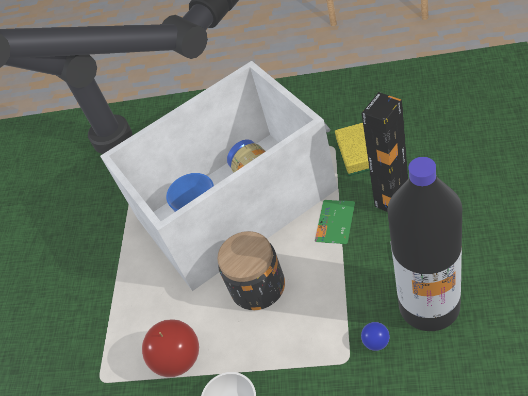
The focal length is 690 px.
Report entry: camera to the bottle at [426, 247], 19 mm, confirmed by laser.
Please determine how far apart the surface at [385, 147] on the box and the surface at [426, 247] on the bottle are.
221 mm

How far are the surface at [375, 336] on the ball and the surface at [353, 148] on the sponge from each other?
361 mm

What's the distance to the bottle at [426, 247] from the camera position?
About 814 mm, going by the photo. Is 19 mm a typo?

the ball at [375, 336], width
38 mm

